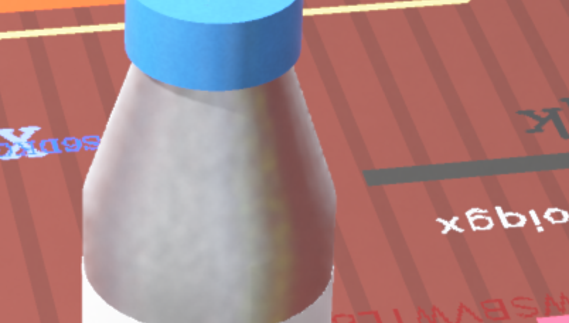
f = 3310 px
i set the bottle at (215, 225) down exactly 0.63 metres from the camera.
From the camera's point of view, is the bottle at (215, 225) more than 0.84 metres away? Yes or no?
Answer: No.
